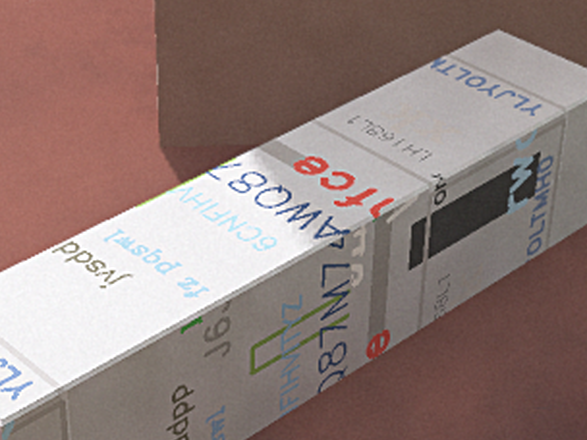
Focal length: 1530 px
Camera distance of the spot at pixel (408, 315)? It's 37.2 cm away.
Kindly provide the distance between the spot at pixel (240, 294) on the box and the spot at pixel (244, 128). Close to 13.3 cm.
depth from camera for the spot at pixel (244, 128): I'd estimate 44.7 cm.
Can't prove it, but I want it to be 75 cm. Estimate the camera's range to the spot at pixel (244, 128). About 44.7 cm.
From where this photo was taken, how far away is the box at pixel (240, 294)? It's 32 cm away.
